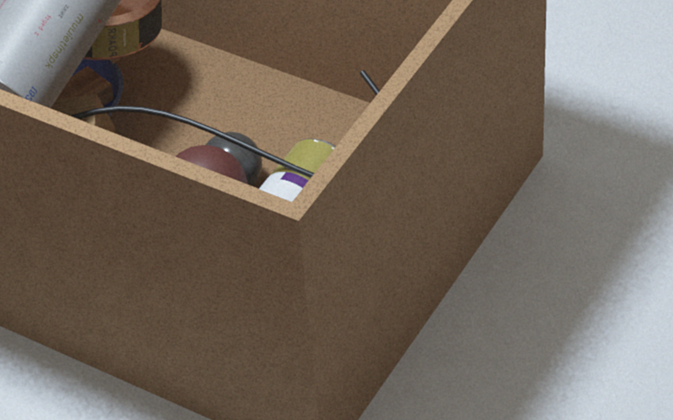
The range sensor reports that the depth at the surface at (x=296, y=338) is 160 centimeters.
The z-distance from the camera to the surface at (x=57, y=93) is 182 centimeters.
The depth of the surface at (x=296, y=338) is 160 centimeters.
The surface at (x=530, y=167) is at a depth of 193 centimeters.
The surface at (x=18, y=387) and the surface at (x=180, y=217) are 31 centimeters apart.
